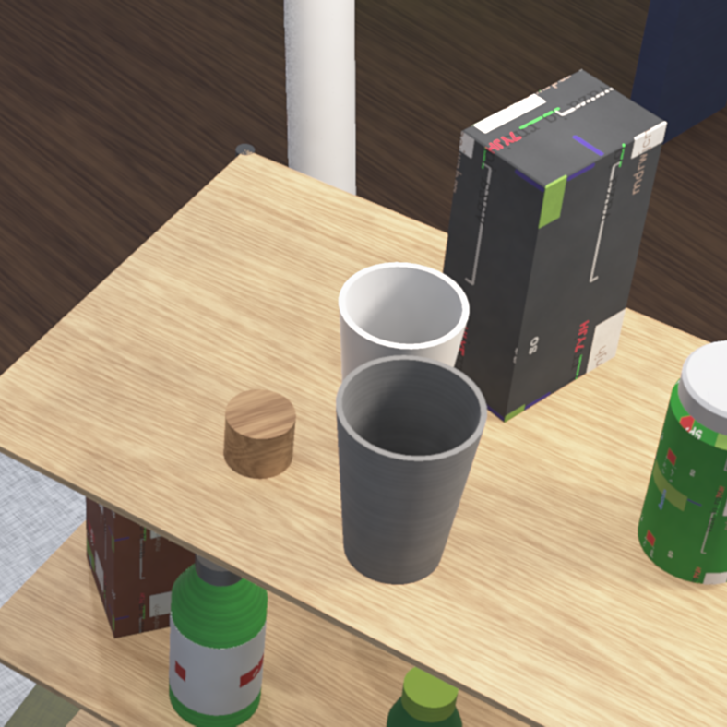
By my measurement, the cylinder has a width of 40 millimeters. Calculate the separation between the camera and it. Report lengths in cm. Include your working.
Physical size ≈ 4.0 cm, as given
Endpoints: (224, 432), (294, 436)
Size in pixels = √((294 - 224)² + (436 - 432)²) = 70 px
Focal length ≈ 2090 px
Depth = focal length × physical size / size in pixels = 2090 × 4.0 / 70 = 119.4 cm
